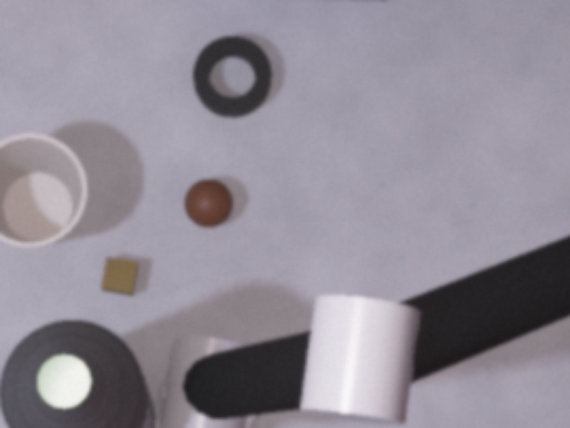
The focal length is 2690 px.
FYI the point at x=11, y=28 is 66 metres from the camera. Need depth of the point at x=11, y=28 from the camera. 66 metres can't be right. It looks like about 1.89 metres.
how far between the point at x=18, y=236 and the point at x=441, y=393 About 0.31 metres
